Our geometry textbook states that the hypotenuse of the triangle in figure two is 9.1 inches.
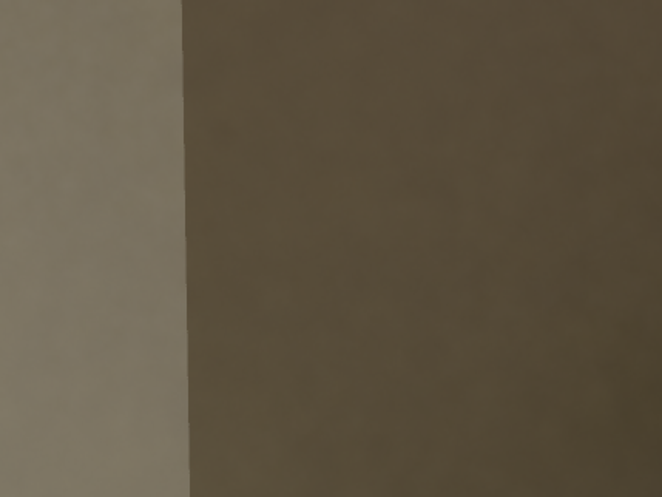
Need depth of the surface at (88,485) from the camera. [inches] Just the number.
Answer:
45.7
